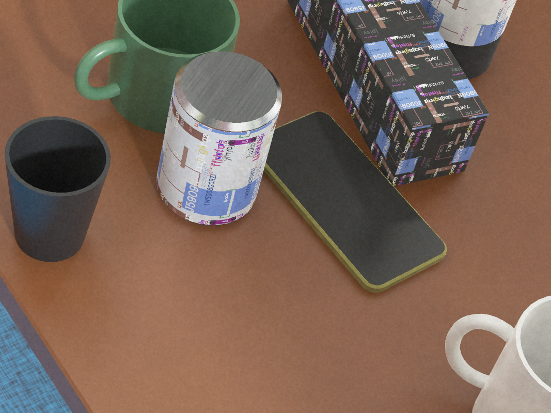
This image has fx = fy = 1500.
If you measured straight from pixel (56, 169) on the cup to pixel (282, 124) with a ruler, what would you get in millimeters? 200
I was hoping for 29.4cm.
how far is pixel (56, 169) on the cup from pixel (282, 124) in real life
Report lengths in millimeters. 200
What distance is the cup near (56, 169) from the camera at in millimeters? 1033
